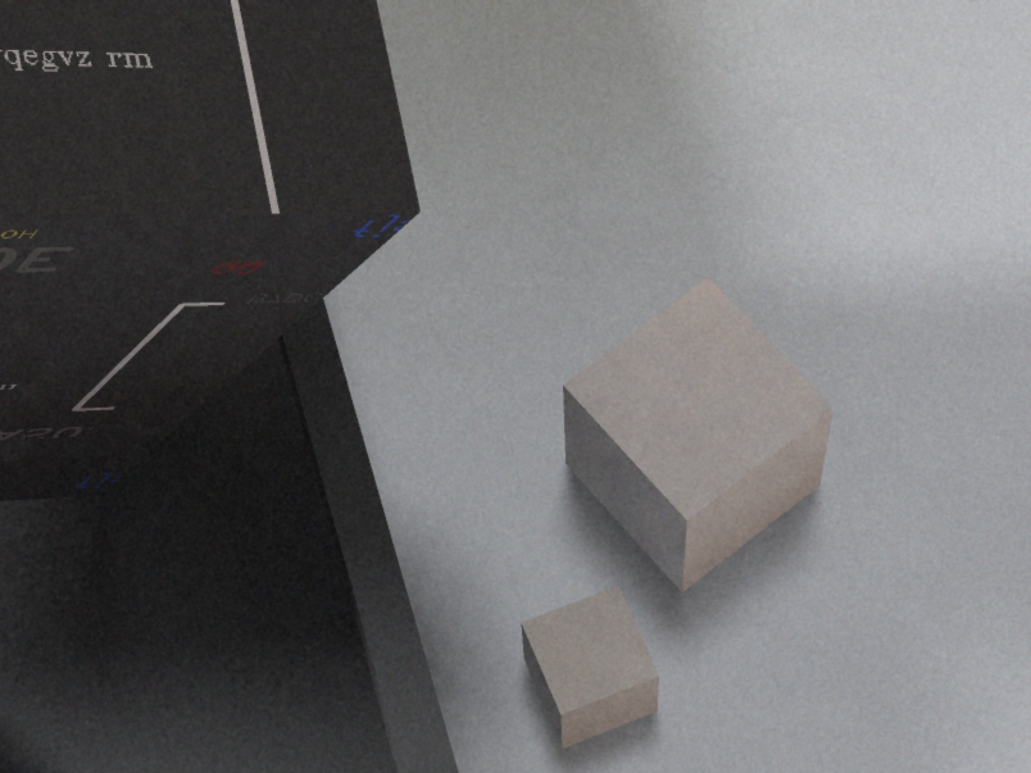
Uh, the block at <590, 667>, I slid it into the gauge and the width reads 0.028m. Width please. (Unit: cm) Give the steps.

True size ≈ 2.8 cm (from the question)
So the width is 2.8 cm.
